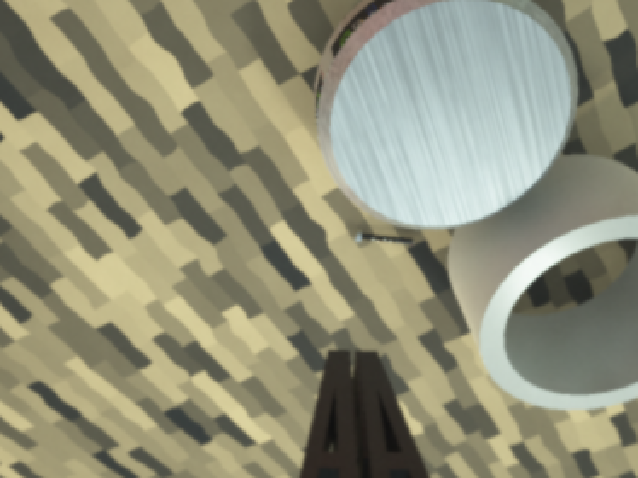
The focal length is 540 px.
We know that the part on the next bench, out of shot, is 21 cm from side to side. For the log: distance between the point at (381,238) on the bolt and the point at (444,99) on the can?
Roughly 7.9 cm

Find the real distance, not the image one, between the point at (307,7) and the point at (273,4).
Roughly 1.2 cm

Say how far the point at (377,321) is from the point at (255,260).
Roughly 6.8 cm

